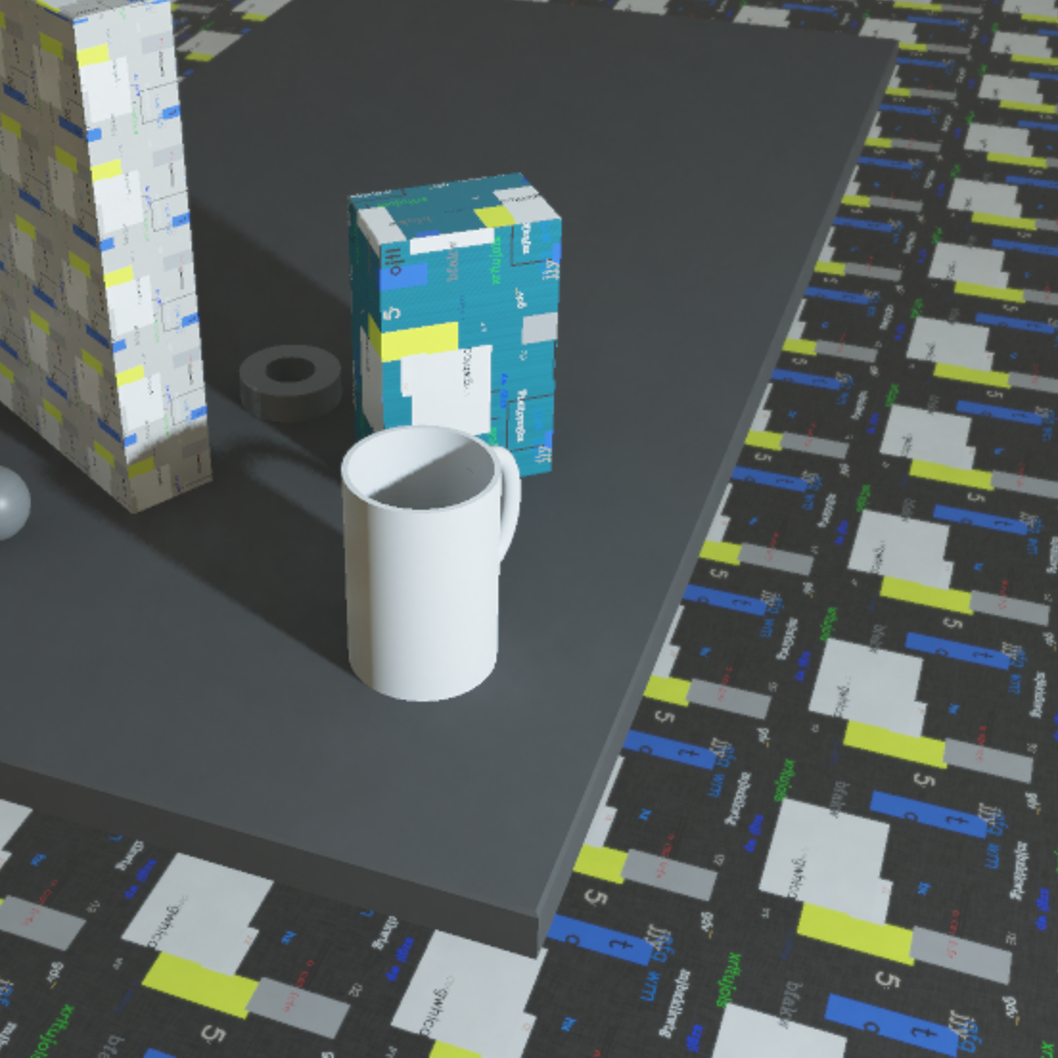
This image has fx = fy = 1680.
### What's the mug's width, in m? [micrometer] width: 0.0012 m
That 0.0012 m doesn't fit this picture. I'd estimate 0.071 m.

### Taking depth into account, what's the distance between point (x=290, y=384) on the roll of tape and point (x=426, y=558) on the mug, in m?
0.291 m.

